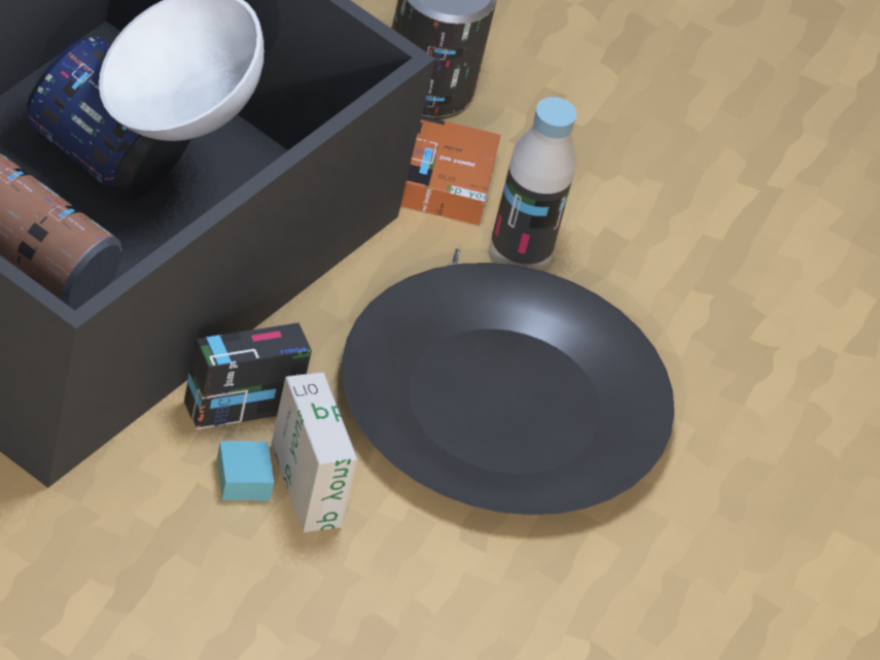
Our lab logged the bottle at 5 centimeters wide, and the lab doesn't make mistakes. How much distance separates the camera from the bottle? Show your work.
Real size ≈ 5.0 cm (from the question)
Edges: (506, 175), (568, 191)
Apparent size = sqrt((568 - 506)^2 + (191 - 175)^2) = 64 px
Focal length ≈ 5460 px
Distance = focal length * real size / apparent size = 5460 * 5.0 / 64 = 426.6 cm
